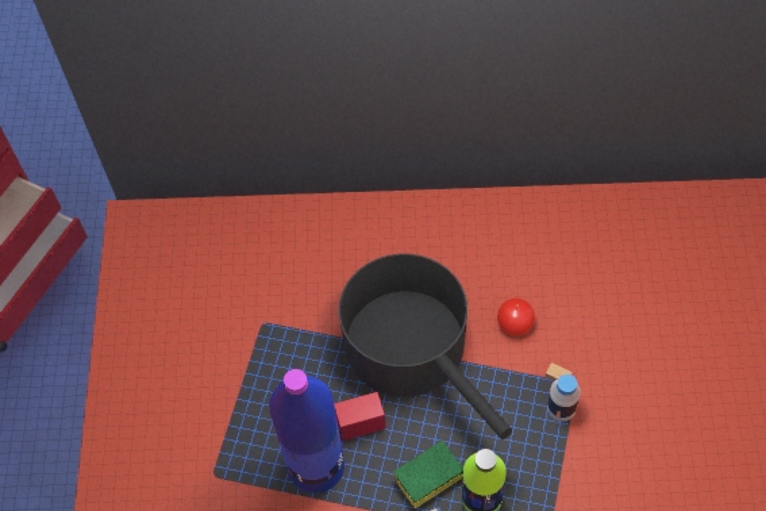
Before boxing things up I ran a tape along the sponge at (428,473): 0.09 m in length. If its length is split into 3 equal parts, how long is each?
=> 0.03 m.
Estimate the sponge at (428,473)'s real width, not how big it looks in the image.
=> ~0.06 m.
